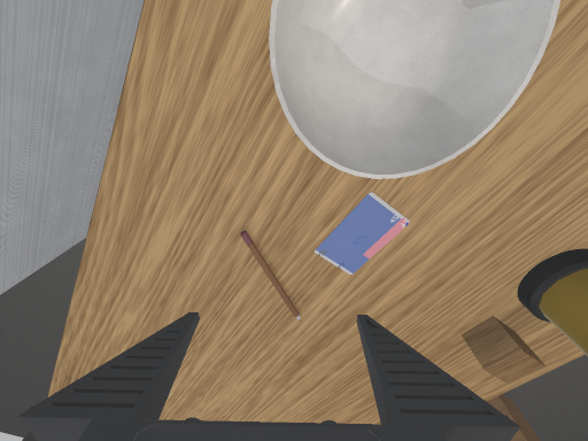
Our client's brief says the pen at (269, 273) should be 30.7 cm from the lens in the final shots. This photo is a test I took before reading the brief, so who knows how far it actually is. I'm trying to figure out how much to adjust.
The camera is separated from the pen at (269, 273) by 26.2 cm.
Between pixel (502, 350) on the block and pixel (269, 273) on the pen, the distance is 27.4 cm.
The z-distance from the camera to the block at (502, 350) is 26.5 cm.
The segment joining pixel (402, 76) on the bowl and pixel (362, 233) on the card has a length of 13.7 cm.
